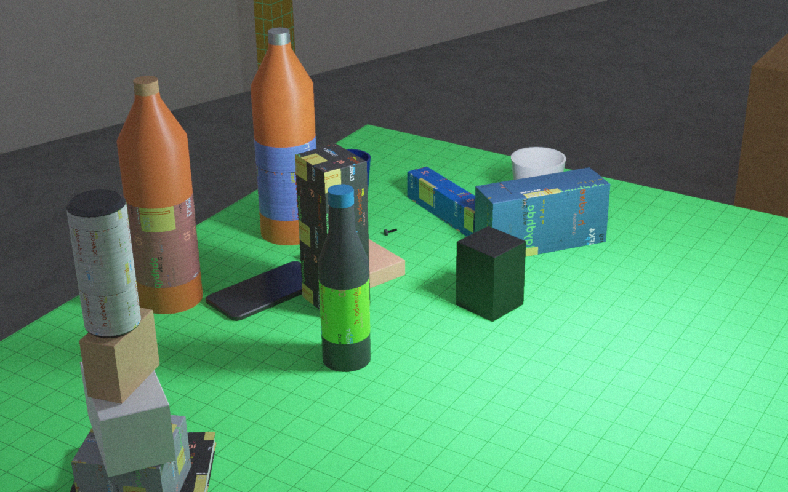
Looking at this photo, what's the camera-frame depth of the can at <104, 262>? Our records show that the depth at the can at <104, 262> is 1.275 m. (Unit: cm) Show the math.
Distance from the camera ≈ 127.5 cm (given)
Answer: 127.5 cm
